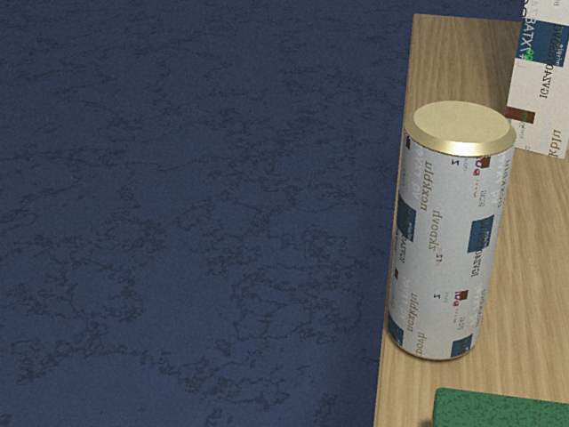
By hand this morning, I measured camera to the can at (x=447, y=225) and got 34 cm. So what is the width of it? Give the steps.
Depth = 34.0 cm (as stated)
Edges: (395, 225), (497, 235)
Apparent size = √((497 - 395)² + (235 - 225)²) = 102 px
Focal length ≈ 680 px
Physical size = depth × apparent size / focal length = 34.0 × 102 / 680 = 5.1 cm
